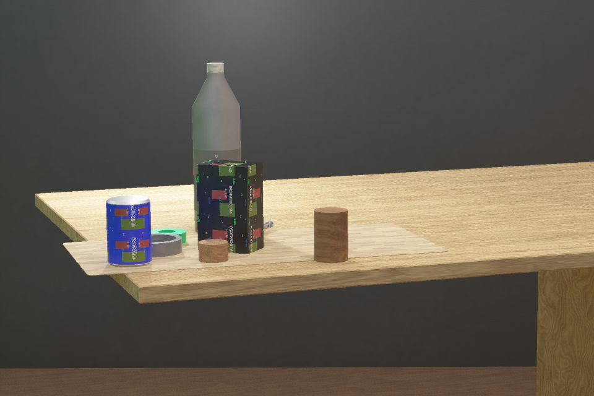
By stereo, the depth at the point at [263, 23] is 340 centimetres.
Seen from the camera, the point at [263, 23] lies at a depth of 340 centimetres.
